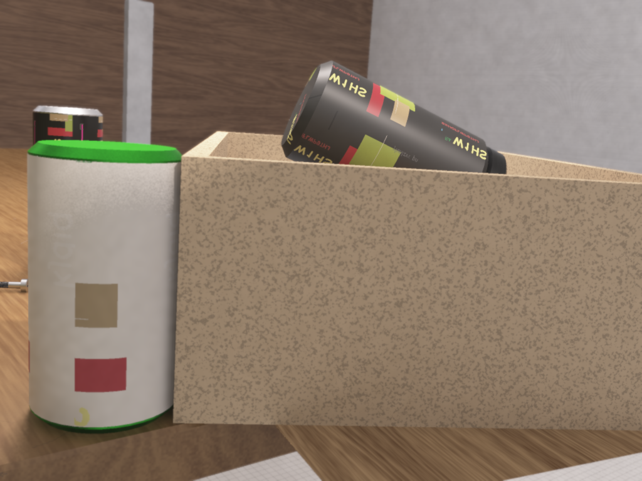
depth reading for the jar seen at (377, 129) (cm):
43.7
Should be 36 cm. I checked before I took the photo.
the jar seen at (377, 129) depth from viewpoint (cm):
36
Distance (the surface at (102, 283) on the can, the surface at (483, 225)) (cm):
13.7
